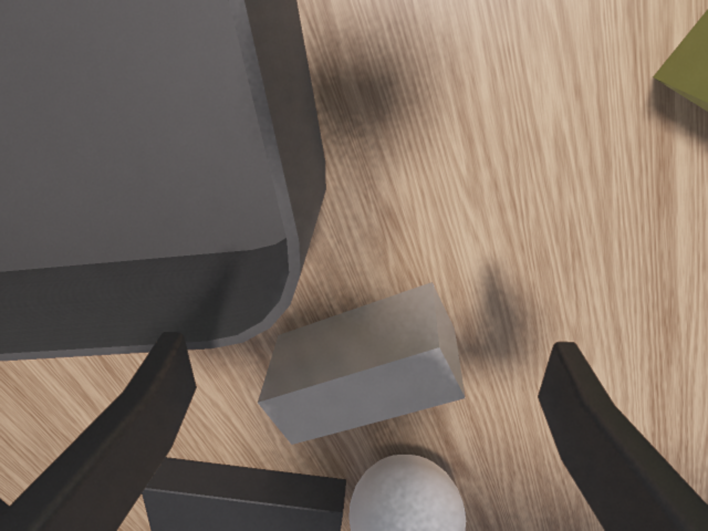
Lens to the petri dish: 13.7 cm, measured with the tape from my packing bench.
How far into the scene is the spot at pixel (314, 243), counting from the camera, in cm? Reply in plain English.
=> Along the camera's viewing axis, the spot at pixel (314, 243) is 22.7 cm out.
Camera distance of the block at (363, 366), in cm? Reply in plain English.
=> Seen from the camera, the block at (363, 366) lies at a depth of 20.6 cm.
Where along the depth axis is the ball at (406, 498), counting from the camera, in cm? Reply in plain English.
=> The distance between the lens and the ball at (406, 498) is 25.6 cm.
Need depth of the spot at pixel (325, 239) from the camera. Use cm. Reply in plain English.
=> The depth of the spot at pixel (325, 239) is 22.5 cm.
